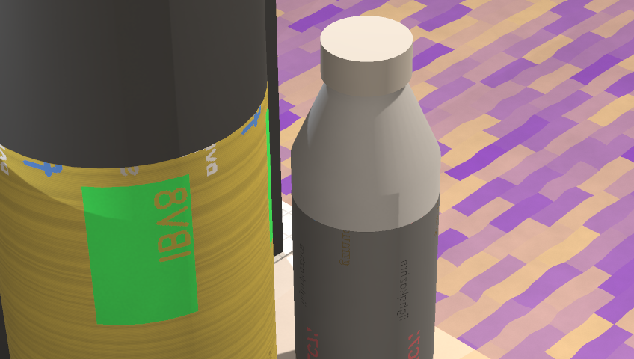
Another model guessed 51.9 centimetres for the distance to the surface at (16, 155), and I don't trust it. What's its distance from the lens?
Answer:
45.7 centimetres.
